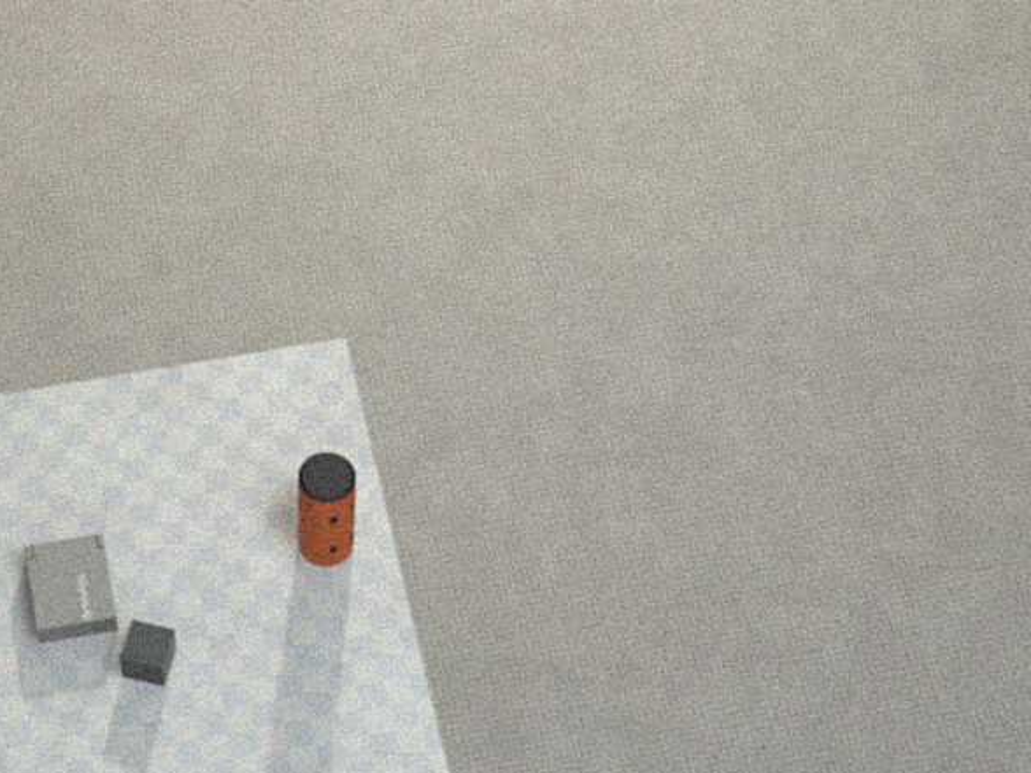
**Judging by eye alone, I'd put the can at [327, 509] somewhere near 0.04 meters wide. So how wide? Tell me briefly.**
0.05 meters, roughly.

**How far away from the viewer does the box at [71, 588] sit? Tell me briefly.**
Roughly 2.52 meters from the viewpoint.

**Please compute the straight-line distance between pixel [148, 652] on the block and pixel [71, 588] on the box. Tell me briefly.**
The distance is about 0.1 meters.

